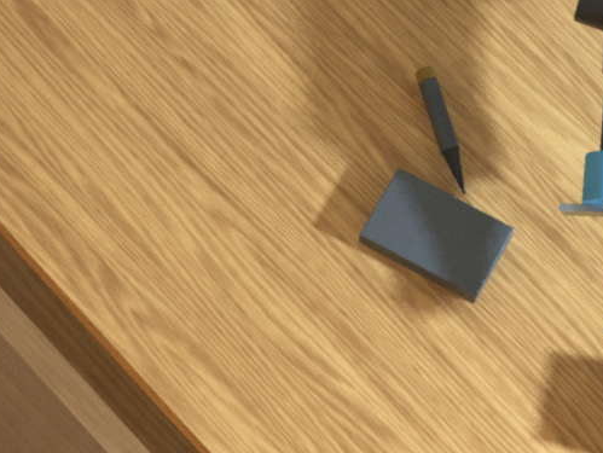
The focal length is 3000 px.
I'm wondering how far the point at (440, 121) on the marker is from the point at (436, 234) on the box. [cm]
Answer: 10 centimeters.
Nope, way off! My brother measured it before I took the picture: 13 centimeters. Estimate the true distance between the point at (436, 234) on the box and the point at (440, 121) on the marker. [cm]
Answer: 13 centimeters.
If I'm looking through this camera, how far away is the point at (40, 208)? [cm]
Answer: 318 centimeters.
